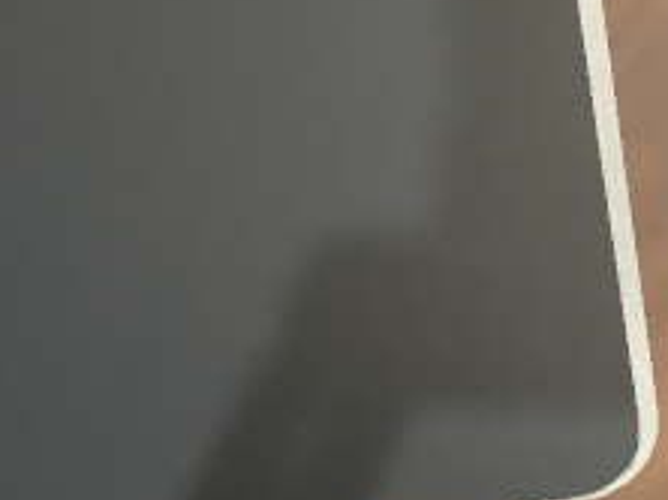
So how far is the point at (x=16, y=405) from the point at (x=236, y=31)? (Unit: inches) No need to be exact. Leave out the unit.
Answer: 2
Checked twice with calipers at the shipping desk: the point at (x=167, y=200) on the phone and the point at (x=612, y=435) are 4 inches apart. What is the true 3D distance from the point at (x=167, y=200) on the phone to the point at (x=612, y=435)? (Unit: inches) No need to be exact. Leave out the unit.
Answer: 4
